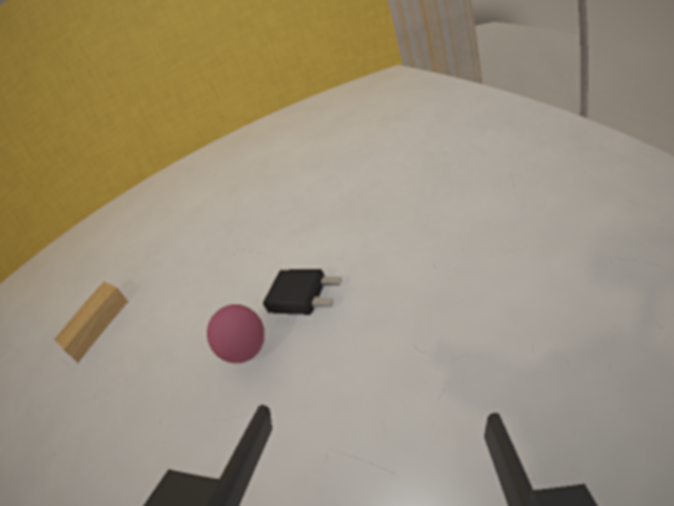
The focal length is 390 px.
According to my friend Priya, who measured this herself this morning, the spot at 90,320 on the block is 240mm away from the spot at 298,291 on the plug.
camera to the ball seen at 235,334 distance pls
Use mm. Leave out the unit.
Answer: 254
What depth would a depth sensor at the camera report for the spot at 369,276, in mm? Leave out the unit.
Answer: 310
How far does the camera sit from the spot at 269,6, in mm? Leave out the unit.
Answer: 629
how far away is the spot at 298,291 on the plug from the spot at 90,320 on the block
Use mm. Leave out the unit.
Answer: 240
